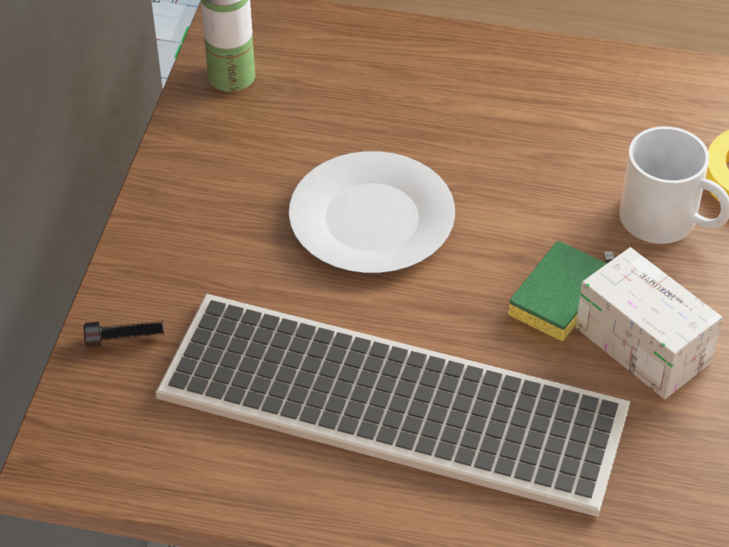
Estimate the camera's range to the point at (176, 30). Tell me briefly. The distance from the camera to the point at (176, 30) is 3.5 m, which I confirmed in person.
Based on your figure, 3.5 m.
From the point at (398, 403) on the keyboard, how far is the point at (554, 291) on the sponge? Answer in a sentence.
I get 0.22 m.
